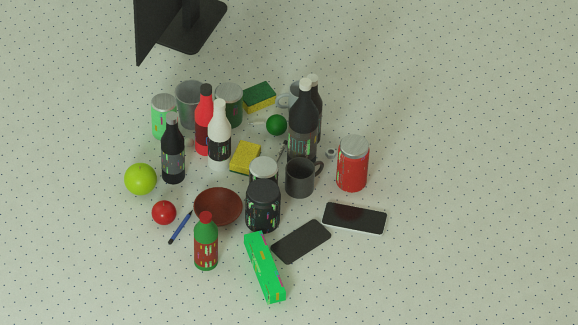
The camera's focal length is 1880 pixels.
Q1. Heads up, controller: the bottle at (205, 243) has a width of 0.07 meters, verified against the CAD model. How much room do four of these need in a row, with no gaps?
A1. 0.28 meters.

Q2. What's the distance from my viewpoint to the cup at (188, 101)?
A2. Approximately 5.95 meters.

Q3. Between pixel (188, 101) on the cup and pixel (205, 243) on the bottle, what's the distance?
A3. Approximately 0.64 meters.

